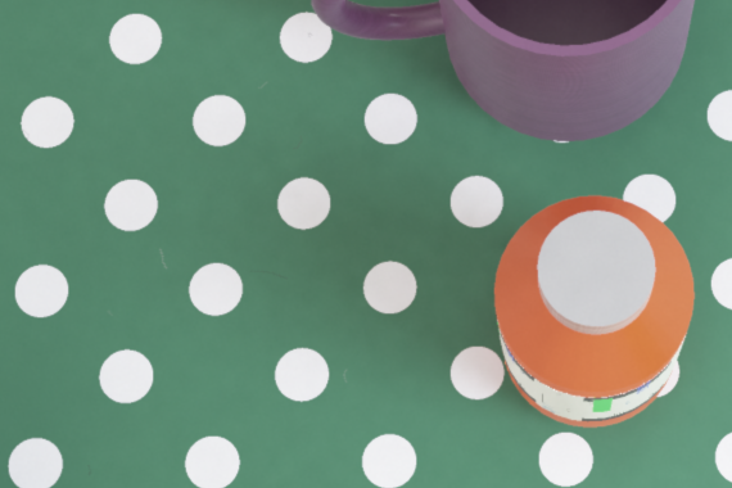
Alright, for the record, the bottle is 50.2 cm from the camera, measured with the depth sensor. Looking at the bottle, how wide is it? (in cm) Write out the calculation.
Depth ≈ 50.2 cm (given)
Edge pixels: (496, 279), (682, 341)
Size in pixels = √((682 − 496)² + (341 − 279)²) = 196 px
Focal length ≈ 2170 px
Physical size = depth × size in pixels / focal length = 50.2 × 196 / 2170 = 4.5 cm
